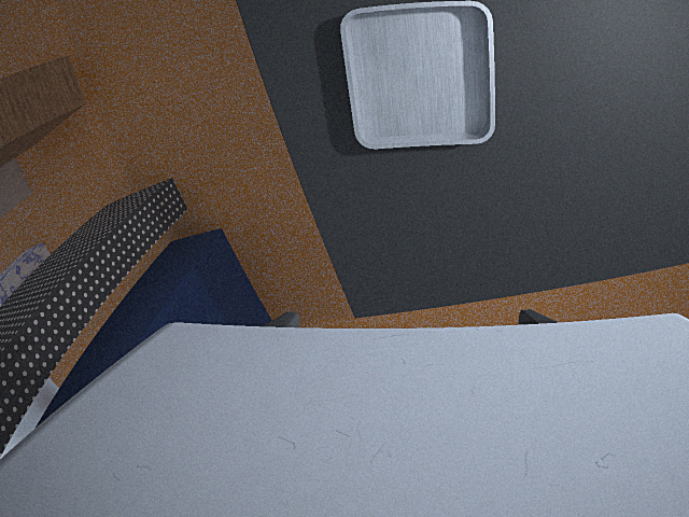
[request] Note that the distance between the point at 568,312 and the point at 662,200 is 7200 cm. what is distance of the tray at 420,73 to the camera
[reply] 35.1 cm
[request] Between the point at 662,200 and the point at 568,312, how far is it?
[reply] It looks closer to 140.6 cm, so I'd double-check that 7200 cm.
